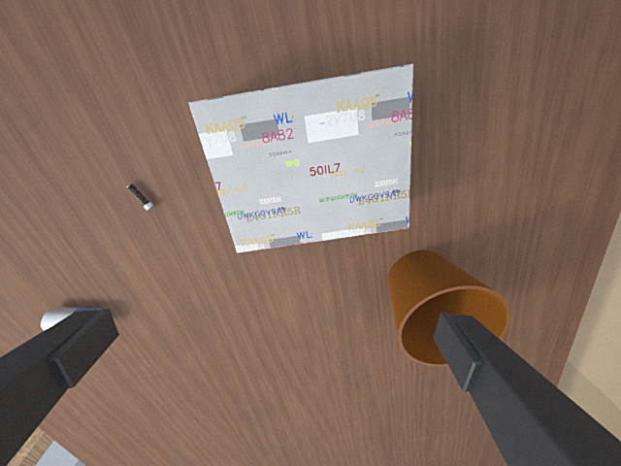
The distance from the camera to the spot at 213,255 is 264mm.
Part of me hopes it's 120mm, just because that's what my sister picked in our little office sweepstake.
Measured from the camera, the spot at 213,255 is 264mm away.
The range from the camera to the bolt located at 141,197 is 227mm.
